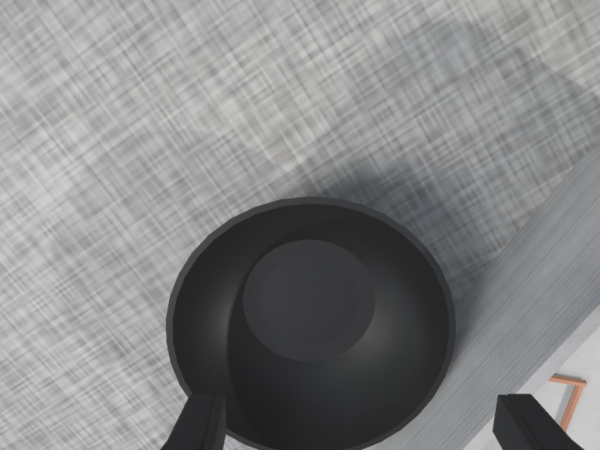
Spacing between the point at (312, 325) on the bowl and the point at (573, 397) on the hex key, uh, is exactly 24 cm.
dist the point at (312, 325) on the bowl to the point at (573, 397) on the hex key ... 24 cm
